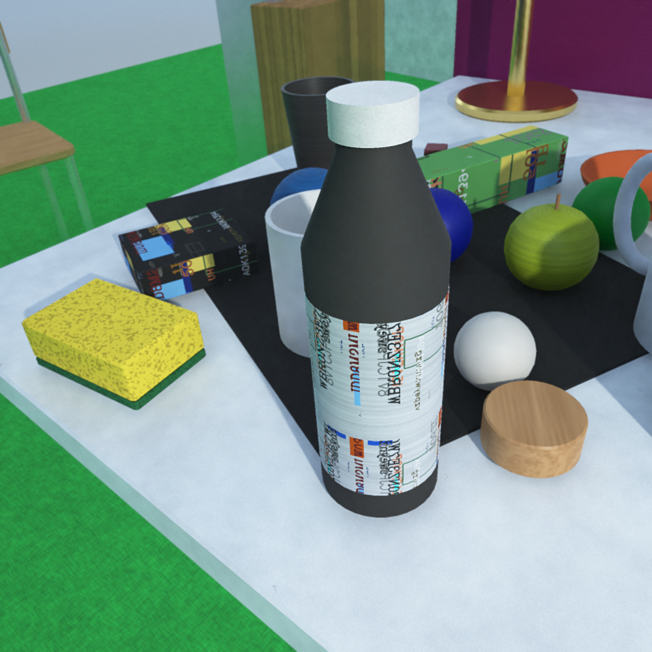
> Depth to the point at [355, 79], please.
about 240.4 cm
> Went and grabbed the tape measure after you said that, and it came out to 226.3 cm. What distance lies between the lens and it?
226.3 cm
